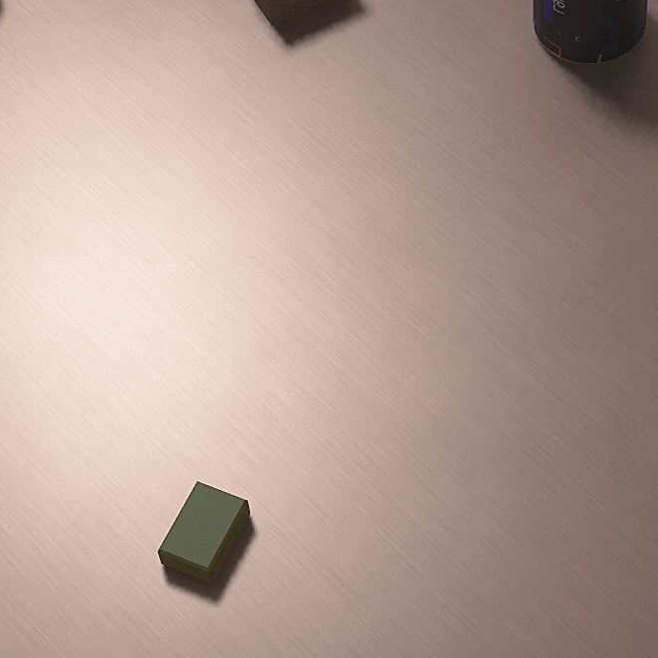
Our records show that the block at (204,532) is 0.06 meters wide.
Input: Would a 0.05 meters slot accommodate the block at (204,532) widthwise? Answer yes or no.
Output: No
